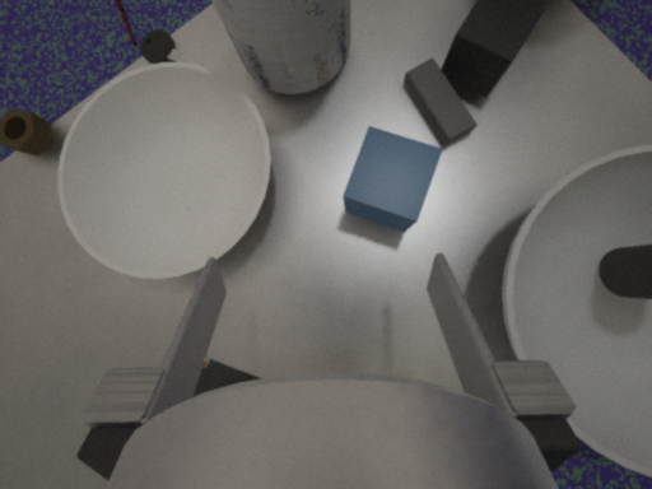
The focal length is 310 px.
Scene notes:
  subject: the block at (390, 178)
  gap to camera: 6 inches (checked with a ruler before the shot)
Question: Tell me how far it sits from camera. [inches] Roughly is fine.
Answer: 6 inches

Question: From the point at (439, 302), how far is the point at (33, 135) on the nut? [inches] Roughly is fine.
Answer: 10 inches

